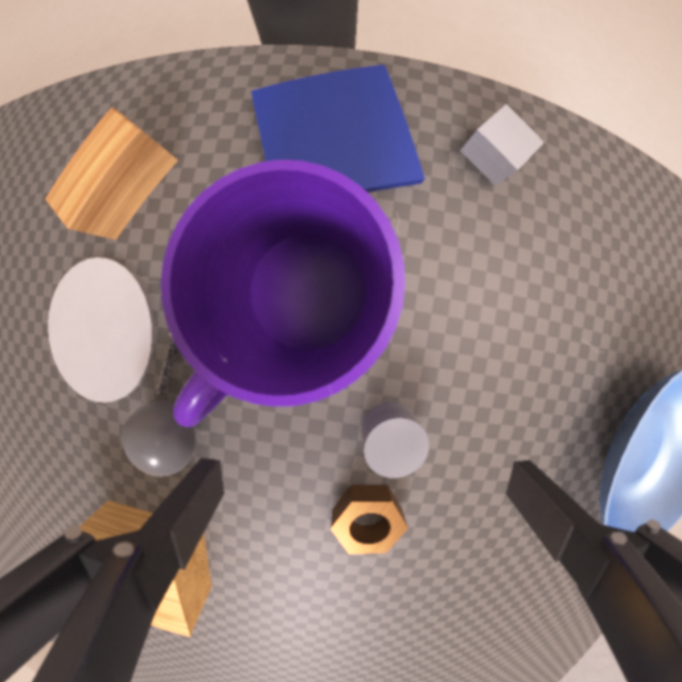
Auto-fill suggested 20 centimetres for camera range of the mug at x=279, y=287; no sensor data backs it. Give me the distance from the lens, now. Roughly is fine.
about 18 centimetres
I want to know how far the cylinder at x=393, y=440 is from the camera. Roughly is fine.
about 16 centimetres
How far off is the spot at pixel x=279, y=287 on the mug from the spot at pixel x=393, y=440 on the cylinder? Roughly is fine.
about 10 centimetres
